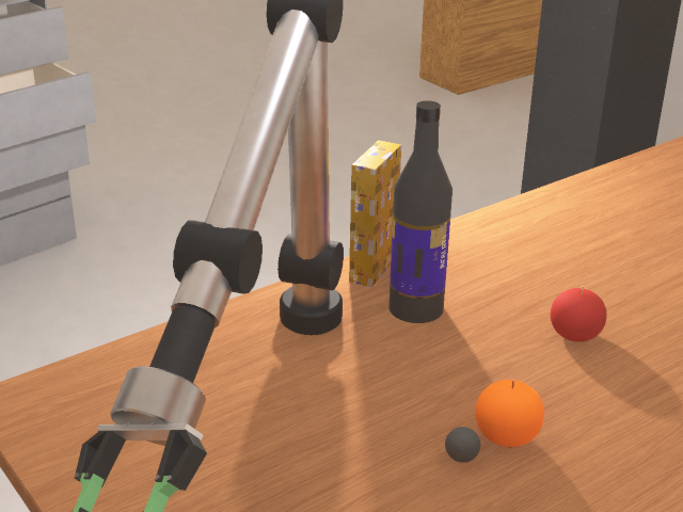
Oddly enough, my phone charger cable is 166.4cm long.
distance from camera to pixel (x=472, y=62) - 412.1cm
